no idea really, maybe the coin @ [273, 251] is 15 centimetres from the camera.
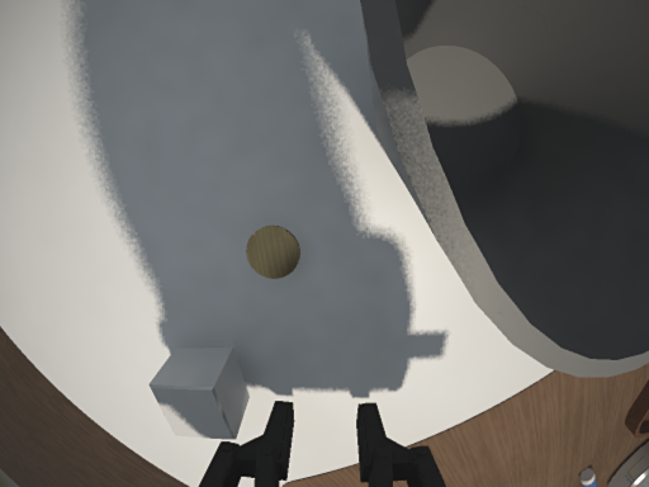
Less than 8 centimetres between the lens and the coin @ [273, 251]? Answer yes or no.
no
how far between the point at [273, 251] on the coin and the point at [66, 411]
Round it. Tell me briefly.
It's about 185 centimetres.
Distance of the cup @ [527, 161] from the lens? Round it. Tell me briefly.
10 centimetres or so.
